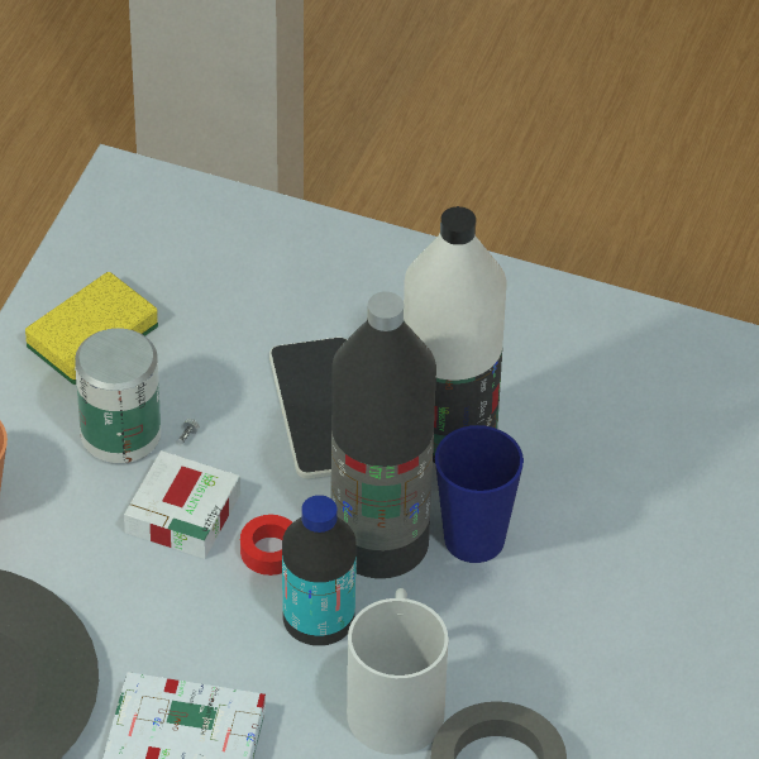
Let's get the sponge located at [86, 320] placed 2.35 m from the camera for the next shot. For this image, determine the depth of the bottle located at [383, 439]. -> 2.97 m.
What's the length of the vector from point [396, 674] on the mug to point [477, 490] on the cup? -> 0.2 m.
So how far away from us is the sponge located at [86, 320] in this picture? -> 3.28 m.
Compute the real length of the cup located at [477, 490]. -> 0.13 m.
